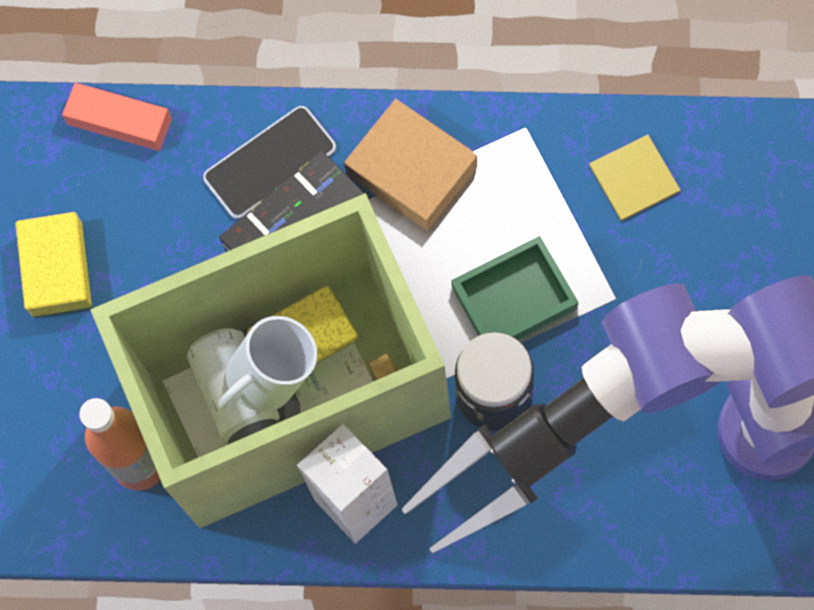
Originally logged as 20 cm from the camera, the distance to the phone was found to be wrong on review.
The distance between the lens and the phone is 215 cm.
